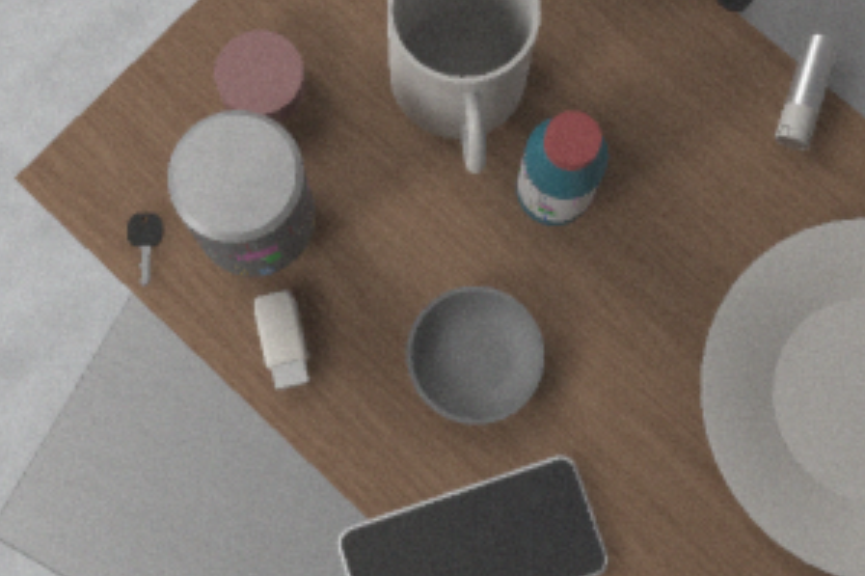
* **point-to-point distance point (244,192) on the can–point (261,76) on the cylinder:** 0.12 m
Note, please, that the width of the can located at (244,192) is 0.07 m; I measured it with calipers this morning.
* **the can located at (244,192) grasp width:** 0.07 m
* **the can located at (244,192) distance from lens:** 0.82 m
